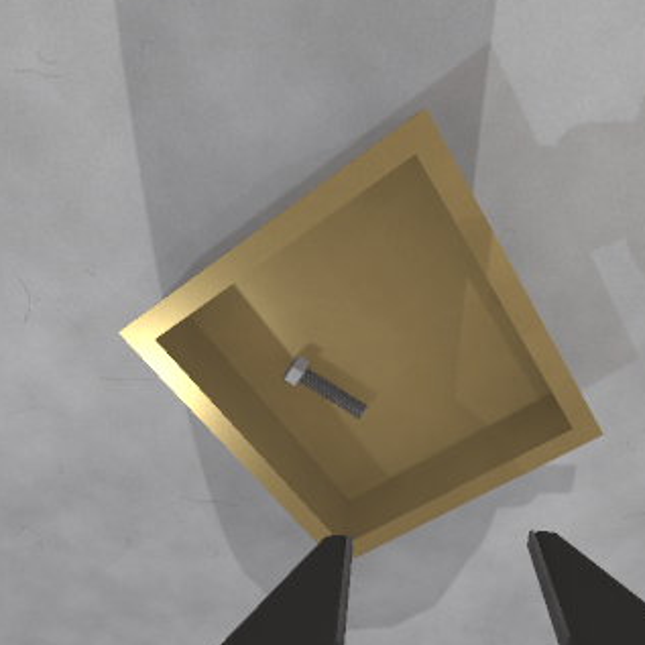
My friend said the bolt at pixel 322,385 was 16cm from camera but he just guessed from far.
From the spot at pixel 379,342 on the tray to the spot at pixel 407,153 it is 6cm.
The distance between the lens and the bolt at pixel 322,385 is 18cm.
